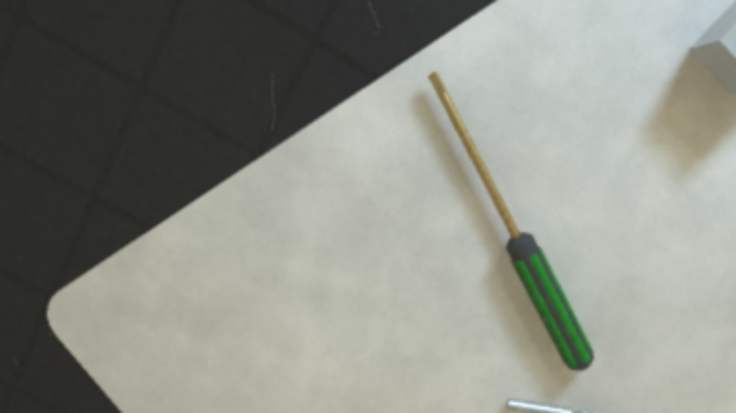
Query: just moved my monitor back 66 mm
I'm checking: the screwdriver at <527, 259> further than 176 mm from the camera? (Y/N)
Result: Y.
